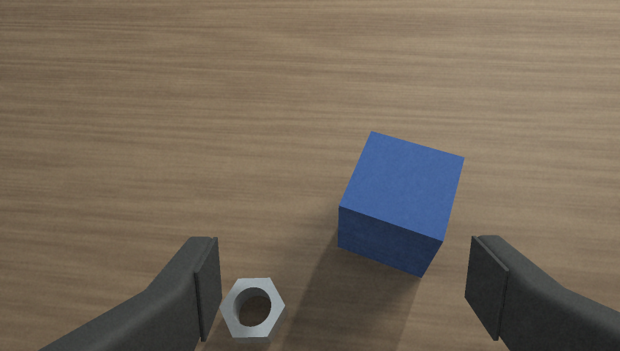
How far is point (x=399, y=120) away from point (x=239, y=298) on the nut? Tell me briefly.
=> About 10.9 centimeters.
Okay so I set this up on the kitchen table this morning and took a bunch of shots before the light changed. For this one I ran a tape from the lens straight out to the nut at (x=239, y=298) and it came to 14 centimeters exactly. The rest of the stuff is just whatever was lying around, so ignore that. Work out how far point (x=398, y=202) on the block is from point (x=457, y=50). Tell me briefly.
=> 13.6 centimeters
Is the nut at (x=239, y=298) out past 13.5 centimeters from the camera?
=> yes
